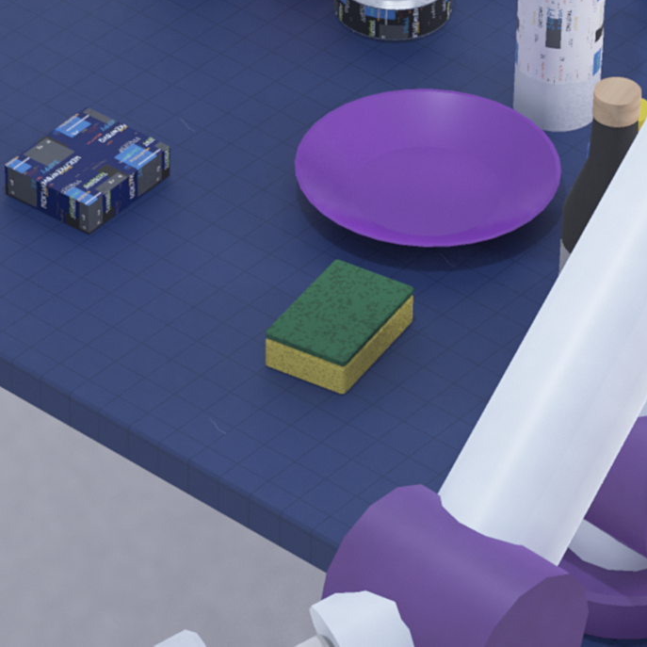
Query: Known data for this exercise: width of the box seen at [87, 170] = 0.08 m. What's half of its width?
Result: 0.04 m.
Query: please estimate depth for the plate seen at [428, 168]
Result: 2.9 m.
